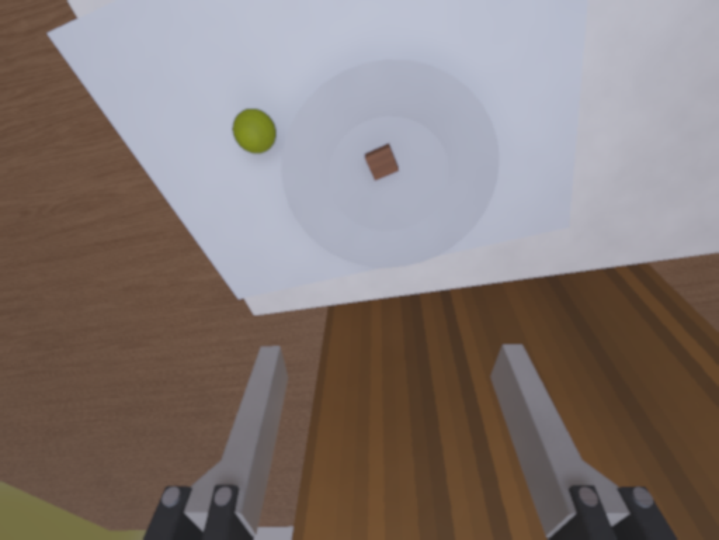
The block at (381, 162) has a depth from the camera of 357 millimetres.
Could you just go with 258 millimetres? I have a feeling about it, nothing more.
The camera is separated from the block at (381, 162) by 357 millimetres.
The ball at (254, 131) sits 320 millimetres from the camera.
